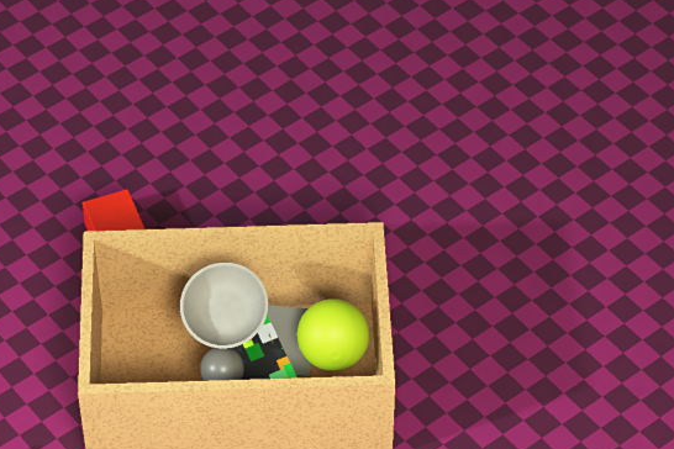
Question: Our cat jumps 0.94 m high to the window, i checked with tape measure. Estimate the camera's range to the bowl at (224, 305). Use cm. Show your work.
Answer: True span: about 8.5 cm
Edge pixels: (180, 305), (267, 305)
Span in the image = 267 - 180 = 87 px
Focal length: about 2300 px
Depth = focal length * true span / span in the image = 2300 * 8.5 / 87 = 224.7 cm
